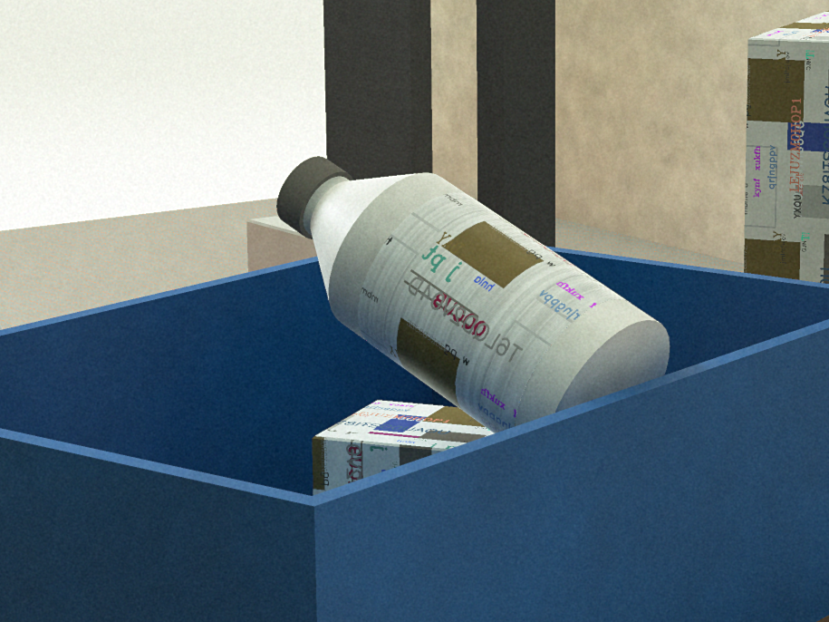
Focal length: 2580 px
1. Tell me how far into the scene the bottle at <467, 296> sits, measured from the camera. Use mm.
936 mm
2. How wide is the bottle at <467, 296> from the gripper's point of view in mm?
67 mm
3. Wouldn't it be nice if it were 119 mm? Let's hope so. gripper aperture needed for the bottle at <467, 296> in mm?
67 mm
